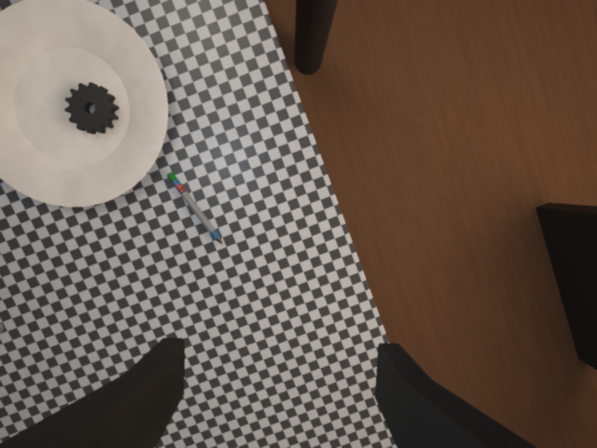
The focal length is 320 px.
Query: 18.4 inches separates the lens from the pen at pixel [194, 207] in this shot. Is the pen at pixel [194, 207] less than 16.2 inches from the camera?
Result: No.
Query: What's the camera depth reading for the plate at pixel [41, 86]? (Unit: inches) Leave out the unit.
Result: 17.6
